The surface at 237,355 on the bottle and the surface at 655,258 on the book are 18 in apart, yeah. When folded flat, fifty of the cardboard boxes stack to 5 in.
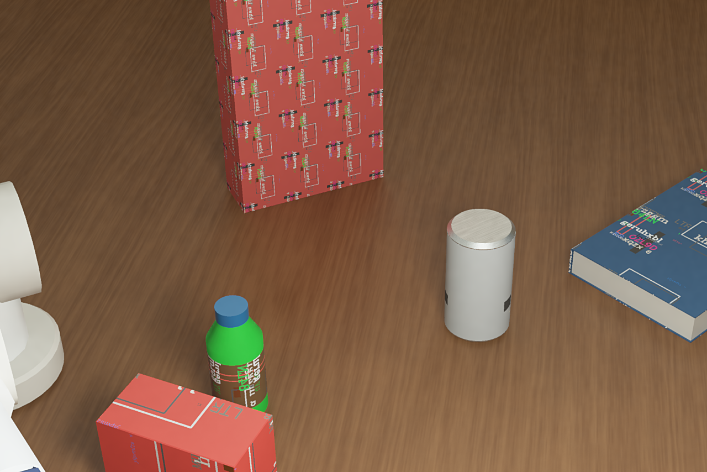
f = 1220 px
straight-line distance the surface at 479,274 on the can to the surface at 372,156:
12.6 in
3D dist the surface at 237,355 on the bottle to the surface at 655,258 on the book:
18 in
